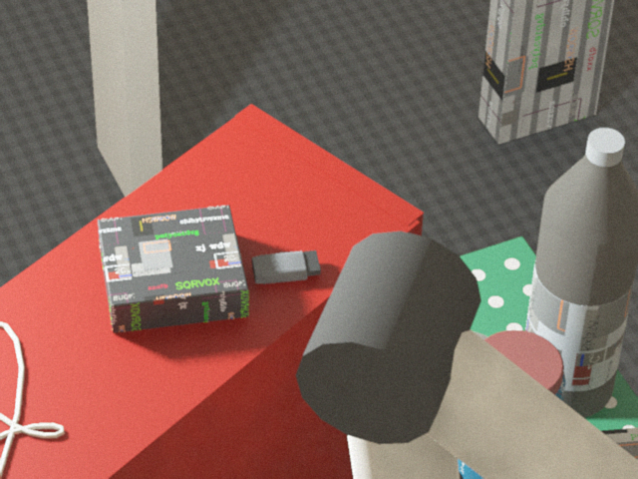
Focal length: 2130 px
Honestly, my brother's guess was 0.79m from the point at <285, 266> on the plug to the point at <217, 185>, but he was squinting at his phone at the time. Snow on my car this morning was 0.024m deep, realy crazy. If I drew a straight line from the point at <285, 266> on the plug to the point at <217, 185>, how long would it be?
0.1m
